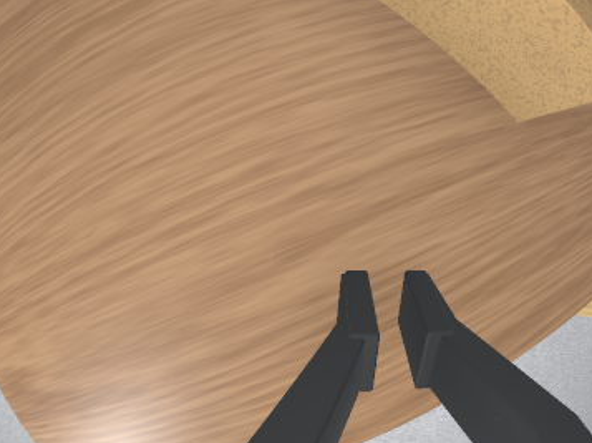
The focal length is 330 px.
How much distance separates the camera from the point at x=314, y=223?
123 millimetres.
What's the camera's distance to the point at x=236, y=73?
119 millimetres.
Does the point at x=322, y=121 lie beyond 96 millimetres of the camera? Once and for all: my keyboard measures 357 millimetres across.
Yes.
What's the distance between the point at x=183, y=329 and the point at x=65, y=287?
58 millimetres.
